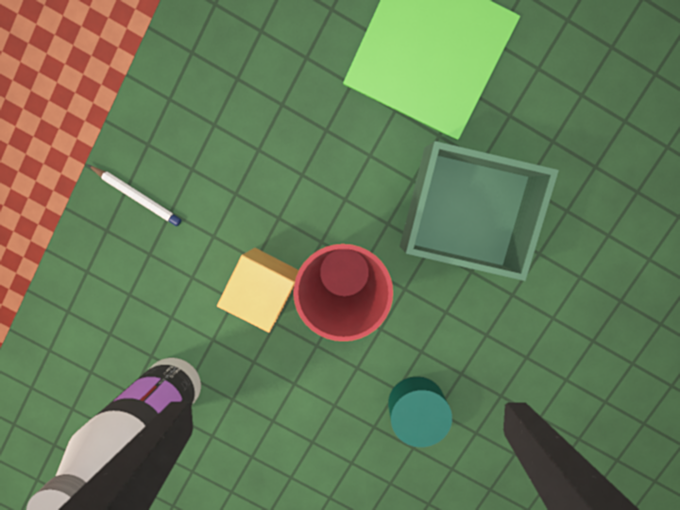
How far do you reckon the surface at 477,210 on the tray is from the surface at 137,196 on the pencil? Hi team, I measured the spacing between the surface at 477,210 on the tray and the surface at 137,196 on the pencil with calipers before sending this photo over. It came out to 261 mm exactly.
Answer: 261 mm
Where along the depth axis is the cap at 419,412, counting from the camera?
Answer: 321 mm
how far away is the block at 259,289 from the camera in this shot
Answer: 293 mm
